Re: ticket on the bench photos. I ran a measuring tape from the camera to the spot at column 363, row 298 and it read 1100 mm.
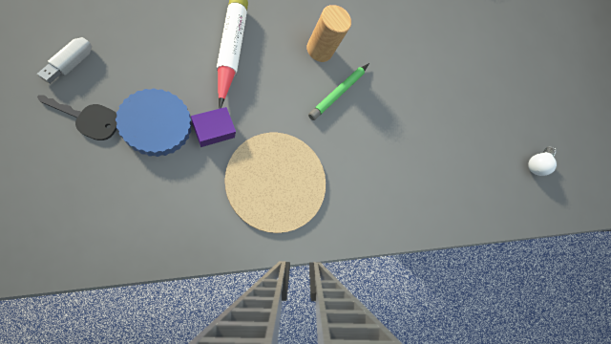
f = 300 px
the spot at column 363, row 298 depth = 1100 mm
